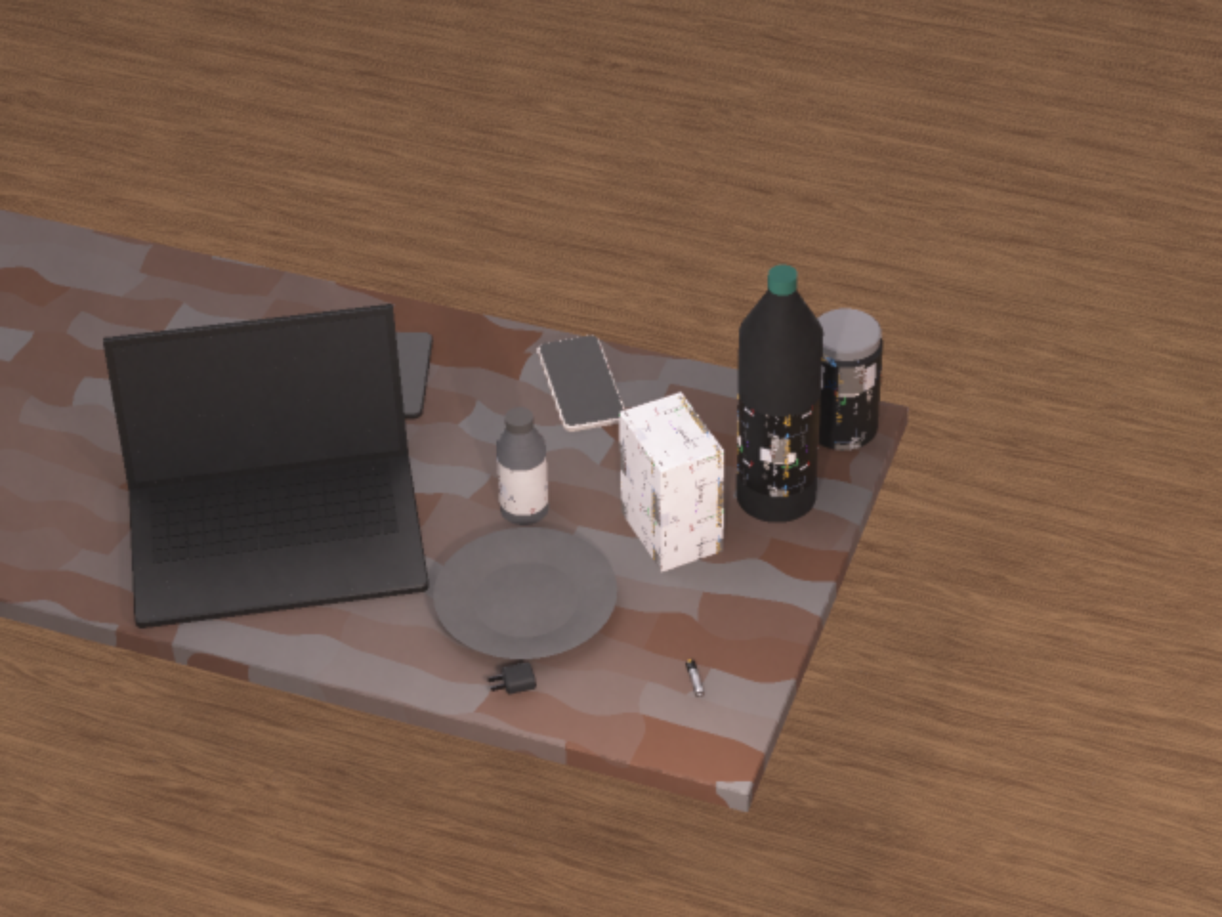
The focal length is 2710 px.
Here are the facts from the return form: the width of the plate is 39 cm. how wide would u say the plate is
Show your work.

True span ≈ 39.0 cm, as given
No estimate is needed, so the answer is 39.0 cm.
